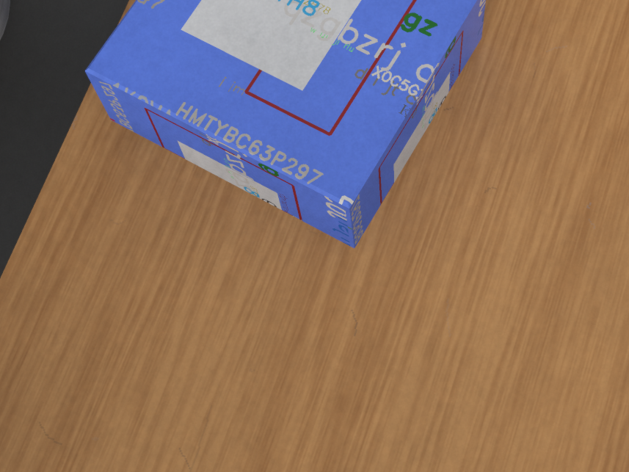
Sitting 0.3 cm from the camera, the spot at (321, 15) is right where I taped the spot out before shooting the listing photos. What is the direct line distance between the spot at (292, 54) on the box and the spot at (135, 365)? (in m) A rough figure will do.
around 0.09 metres
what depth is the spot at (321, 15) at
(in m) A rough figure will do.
It looks closer to 0.3 metres, so I'd double-check that 0.3 cm.
